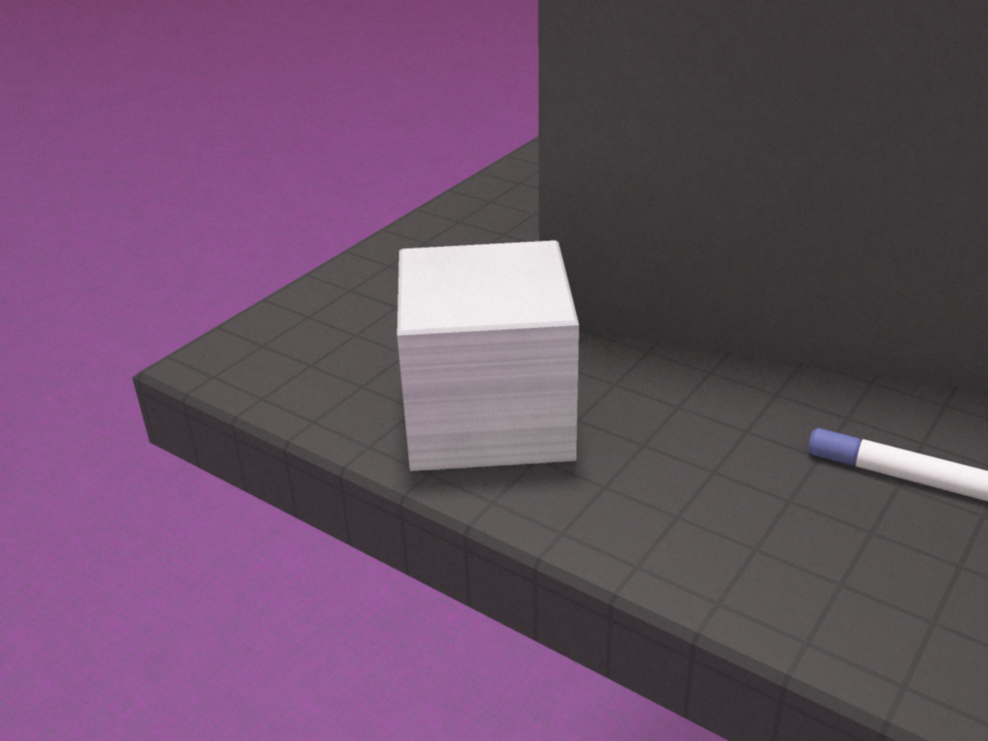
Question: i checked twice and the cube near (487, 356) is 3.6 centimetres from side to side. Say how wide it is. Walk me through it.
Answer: Real size ≈ 3.6 cm (as stated)
No estimate is needed, so the answer is 3.6 cm.
